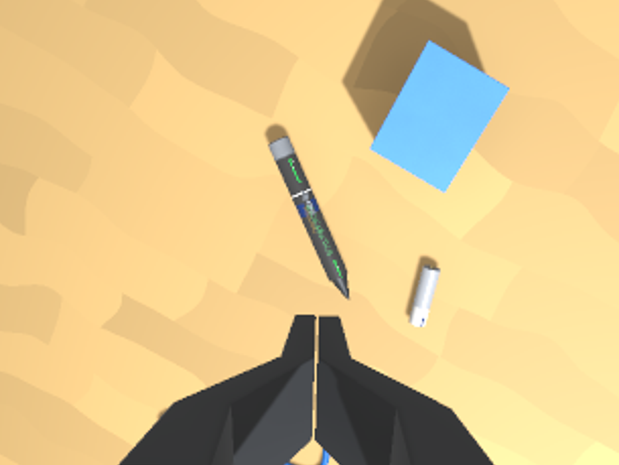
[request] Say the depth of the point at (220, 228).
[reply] 16.8 in or so.
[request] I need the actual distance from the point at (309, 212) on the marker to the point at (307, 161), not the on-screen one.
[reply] Approximately 1.6 in.
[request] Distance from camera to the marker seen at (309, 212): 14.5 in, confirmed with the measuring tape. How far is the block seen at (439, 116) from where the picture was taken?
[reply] 11.5 in.
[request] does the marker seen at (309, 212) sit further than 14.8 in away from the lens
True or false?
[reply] False
